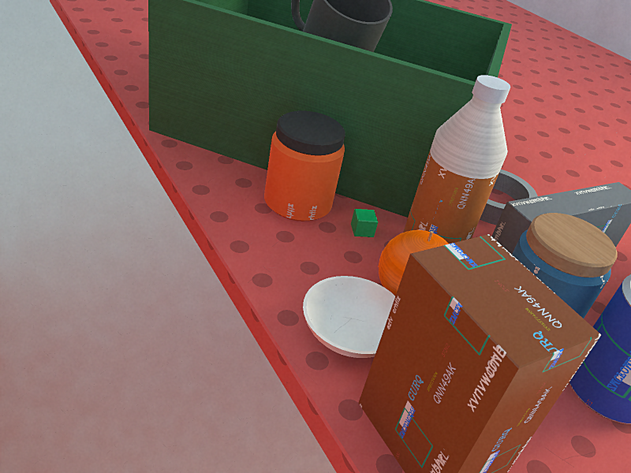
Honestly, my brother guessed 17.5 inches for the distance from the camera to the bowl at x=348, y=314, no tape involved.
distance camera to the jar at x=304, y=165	23.1 inches
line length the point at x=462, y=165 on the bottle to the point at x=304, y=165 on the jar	6.1 inches
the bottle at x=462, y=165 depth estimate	20.9 inches
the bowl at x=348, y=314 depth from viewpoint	20.8 inches
